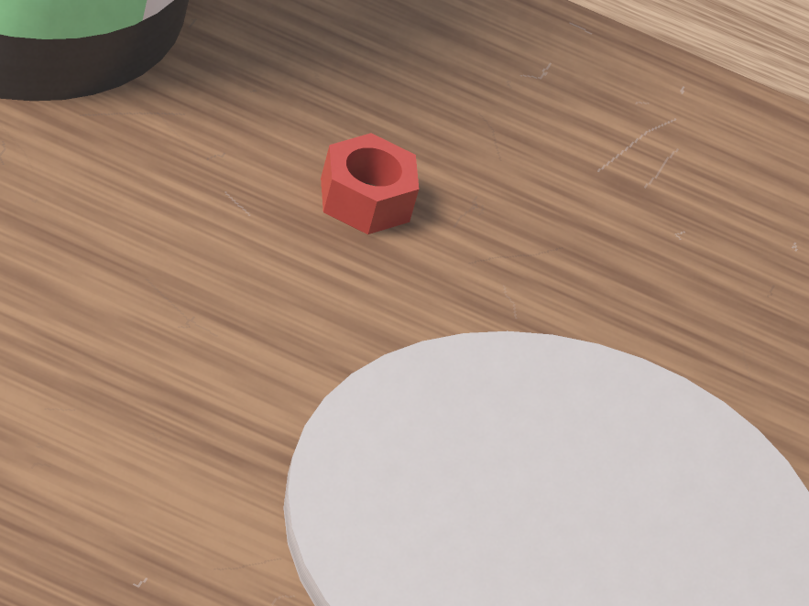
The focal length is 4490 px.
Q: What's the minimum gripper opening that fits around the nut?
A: Measured across, the nut comes to 0.7 inches.
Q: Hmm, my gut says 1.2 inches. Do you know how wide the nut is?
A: Measured across, the nut comes to 0.7 inches.
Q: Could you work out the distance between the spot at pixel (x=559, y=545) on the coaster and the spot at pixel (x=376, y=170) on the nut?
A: A string stretched from the spot at pixel (x=559, y=545) on the coaster to the spot at pixel (x=376, y=170) on the nut would measure 3.7 inches.
